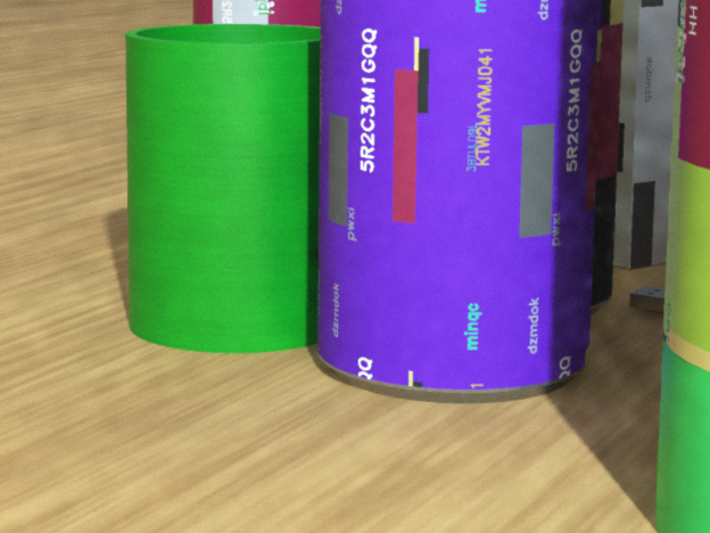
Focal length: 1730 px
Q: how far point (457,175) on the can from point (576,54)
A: 4.4 cm.
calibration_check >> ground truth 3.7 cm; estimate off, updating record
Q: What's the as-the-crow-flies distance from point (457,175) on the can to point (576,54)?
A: 3.7 cm.
